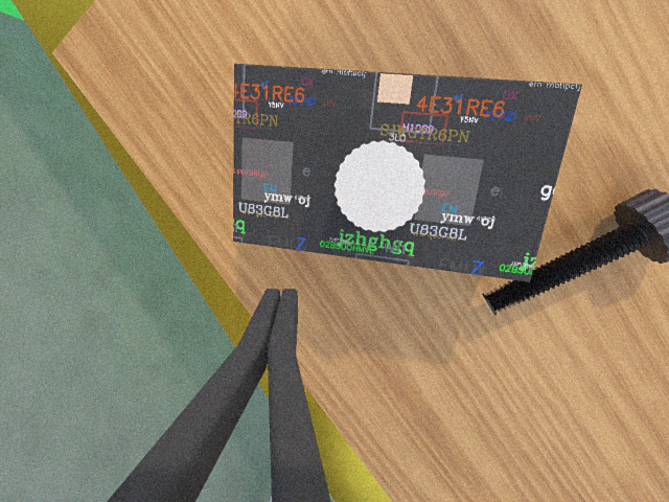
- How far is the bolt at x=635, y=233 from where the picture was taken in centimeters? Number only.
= 14
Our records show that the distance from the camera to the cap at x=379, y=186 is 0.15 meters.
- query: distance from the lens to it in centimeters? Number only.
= 15
